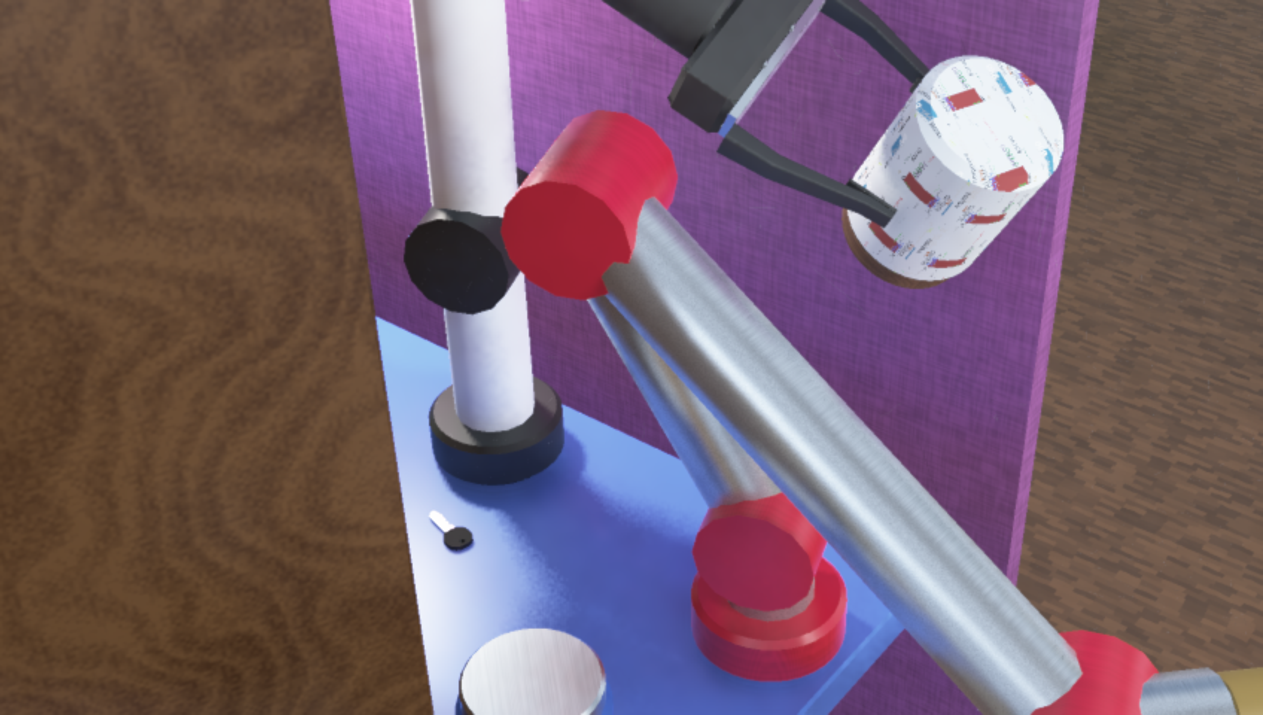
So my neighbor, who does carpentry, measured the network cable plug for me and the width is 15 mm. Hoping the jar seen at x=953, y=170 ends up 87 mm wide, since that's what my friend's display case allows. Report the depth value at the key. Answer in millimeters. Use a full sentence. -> The camera sees the key at a depth of 1144 mm.
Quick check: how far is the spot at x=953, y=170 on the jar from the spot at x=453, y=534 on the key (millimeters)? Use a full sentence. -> The direct distance between the spot at x=953, y=170 on the jar and the spot at x=453, y=534 on the key works out to 431 mm.
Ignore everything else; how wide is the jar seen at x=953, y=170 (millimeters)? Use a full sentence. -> The width across the jar seen at x=953, y=170 works out to 85 mm.
